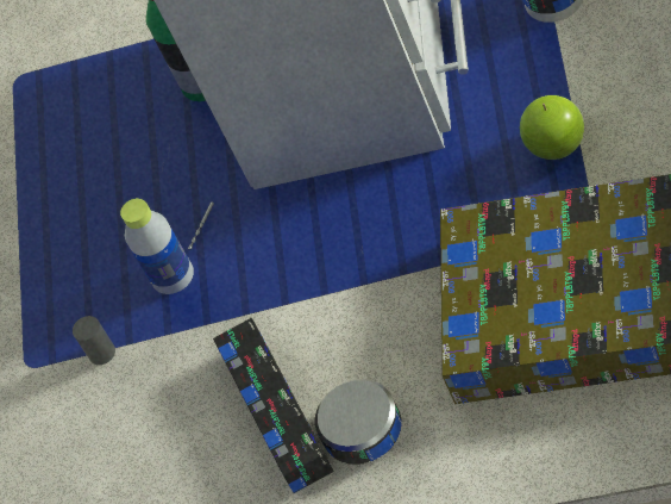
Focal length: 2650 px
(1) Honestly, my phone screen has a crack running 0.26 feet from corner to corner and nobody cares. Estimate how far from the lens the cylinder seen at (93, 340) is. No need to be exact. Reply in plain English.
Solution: Seen from the camera, the cylinder seen at (93, 340) lies at a depth of 9 feet.
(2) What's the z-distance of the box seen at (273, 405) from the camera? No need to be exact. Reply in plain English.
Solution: In camera coordinates, the box seen at (273, 405) has a depth of 9 feet.
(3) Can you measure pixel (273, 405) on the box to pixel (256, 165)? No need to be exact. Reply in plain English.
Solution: The segment joining pixel (273, 405) on the box and pixel (256, 165) has a length of 1 foot.
